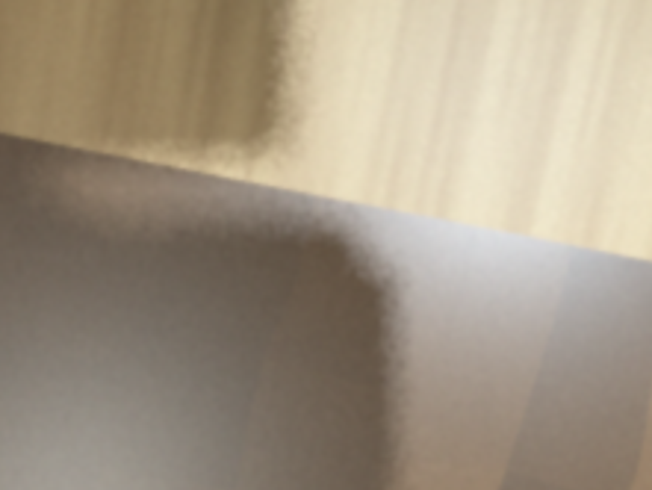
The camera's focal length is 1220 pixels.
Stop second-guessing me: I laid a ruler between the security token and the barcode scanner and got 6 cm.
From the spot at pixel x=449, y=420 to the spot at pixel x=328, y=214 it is 5 cm.
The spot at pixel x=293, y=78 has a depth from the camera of 22 cm.
